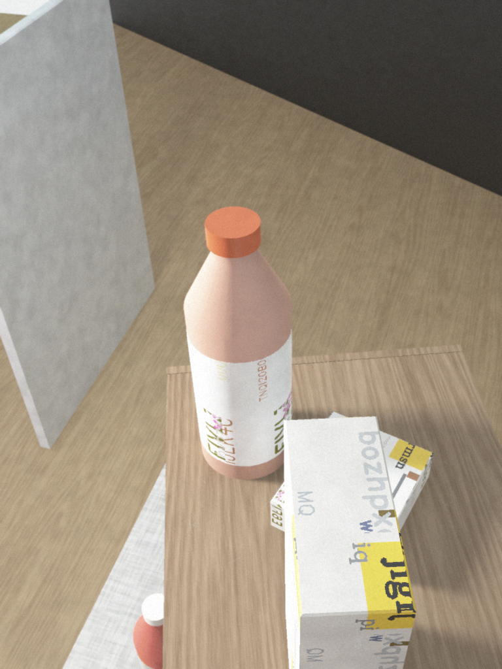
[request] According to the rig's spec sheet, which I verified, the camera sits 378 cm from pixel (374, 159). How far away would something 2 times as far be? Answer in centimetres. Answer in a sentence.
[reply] Going by the figure you gave, it's 756 cm.
